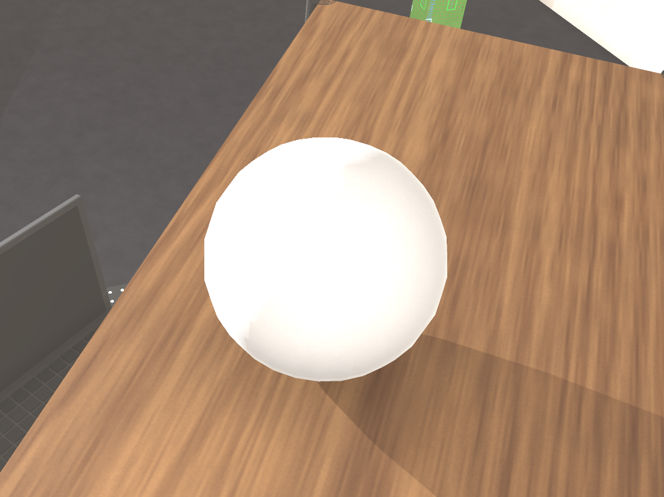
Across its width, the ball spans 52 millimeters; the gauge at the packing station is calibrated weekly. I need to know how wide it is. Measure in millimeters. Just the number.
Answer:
52
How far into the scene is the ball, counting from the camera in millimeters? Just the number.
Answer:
154
